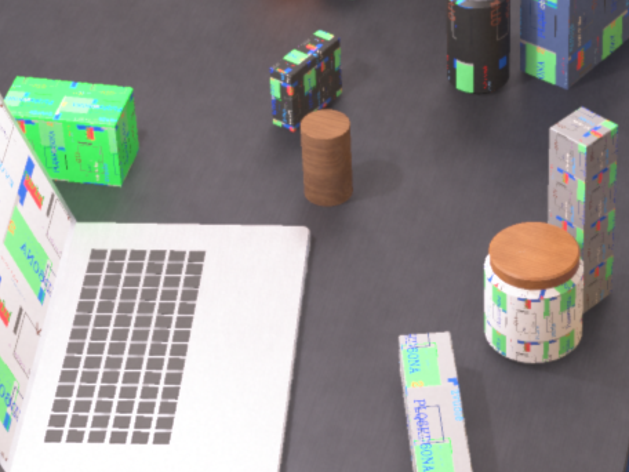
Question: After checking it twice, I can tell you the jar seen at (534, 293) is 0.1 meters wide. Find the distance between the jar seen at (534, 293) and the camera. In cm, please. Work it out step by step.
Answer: Real size = 10.0 cm, as given
Edge pixels: (486, 292), (582, 292)
Apparent size = 582 - 486 = 96 px
Focal length ≈ 2340 px
Distance from the camera = focal length · real size / apparent size = 2340 · 10.0 / 96 = 243.8 cm
